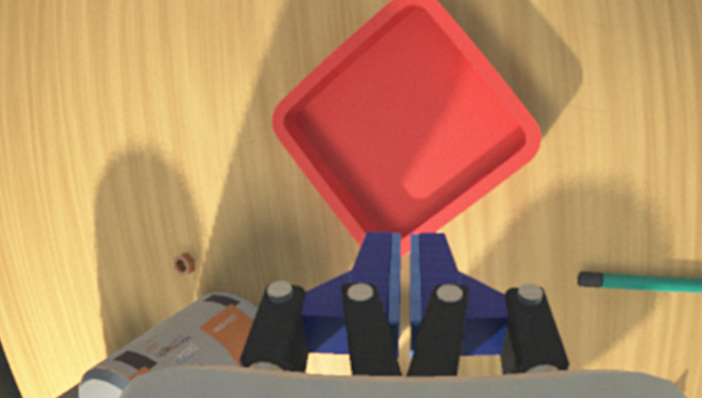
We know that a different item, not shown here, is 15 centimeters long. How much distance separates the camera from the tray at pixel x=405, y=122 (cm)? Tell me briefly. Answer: It's 22 centimeters away.
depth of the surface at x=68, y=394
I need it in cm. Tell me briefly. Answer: Close to 27 centimeters.
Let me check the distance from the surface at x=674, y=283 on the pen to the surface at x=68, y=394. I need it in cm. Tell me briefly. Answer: That's roughly 39 centimeters.
